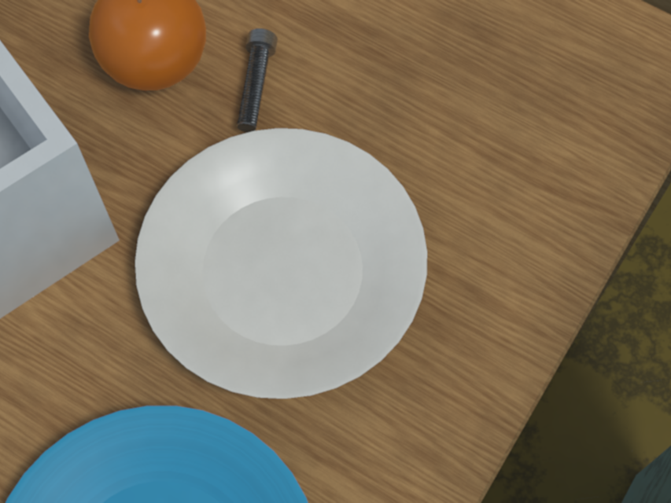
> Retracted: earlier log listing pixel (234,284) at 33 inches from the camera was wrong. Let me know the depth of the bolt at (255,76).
27.5 inches.
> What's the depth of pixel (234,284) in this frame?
25.9 inches.
